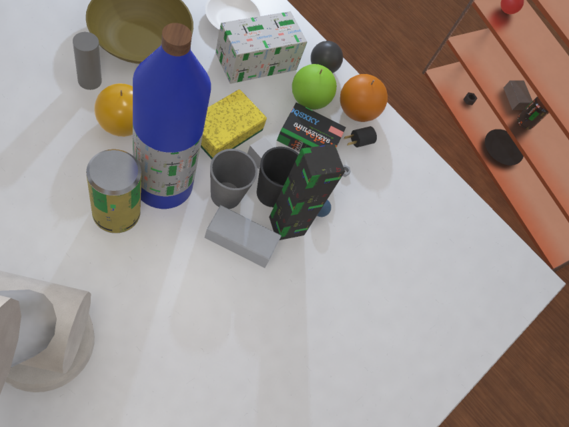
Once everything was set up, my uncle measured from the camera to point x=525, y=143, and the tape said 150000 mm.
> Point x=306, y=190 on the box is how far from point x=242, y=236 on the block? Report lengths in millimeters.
138 mm
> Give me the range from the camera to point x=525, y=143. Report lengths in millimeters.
I think there's been a mix-up: it looks like 1801 mm, not 150000 mm.
